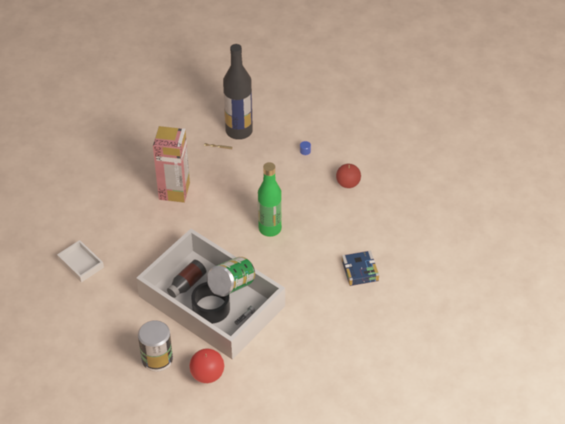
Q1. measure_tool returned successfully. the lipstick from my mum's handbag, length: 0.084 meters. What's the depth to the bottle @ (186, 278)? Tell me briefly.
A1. Maybe 3.05 meters.

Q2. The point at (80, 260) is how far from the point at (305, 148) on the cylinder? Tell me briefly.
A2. Looks like 0.68 meters.

